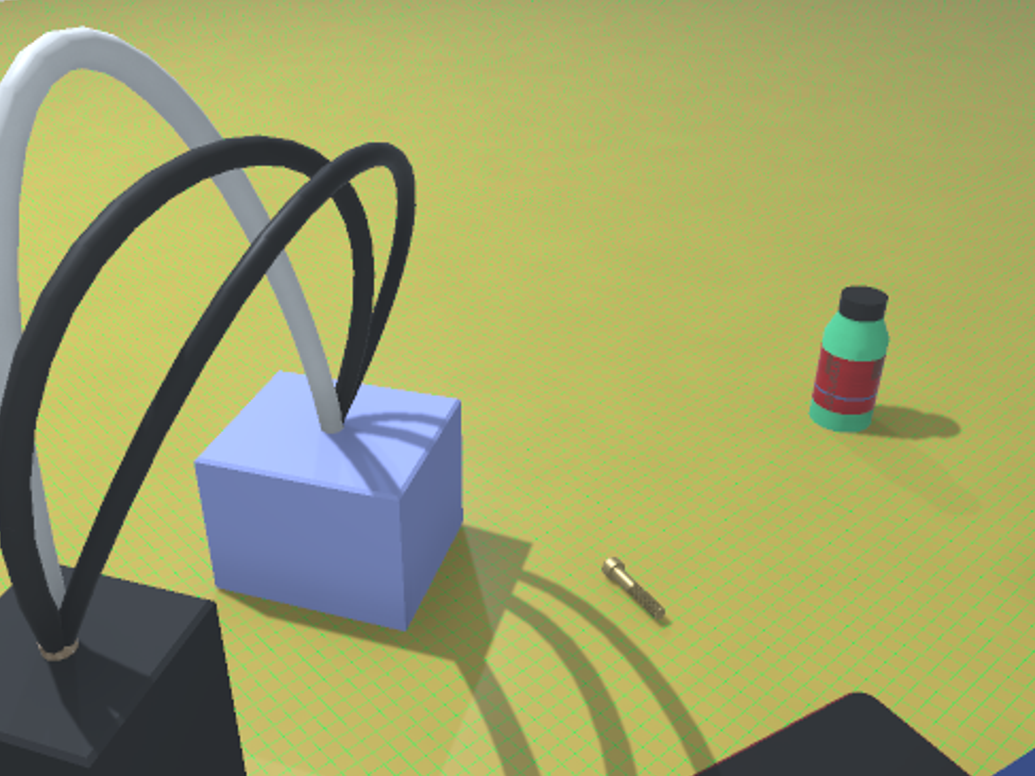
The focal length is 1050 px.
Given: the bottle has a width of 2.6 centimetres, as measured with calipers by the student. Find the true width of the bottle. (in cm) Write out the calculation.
True span = 2.6 cm (as stated)
So the width is 2.6 cm.
